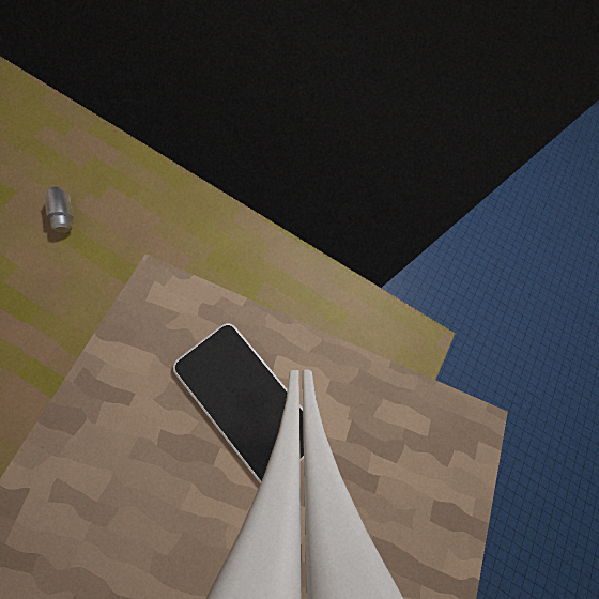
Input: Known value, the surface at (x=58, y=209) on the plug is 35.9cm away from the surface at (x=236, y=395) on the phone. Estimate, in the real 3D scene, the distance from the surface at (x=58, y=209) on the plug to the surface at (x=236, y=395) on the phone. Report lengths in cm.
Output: 35.9cm.
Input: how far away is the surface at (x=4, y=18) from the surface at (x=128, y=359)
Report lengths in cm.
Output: About 174.9cm.
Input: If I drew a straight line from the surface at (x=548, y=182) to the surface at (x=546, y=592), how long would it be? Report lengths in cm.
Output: About 229.1cm.
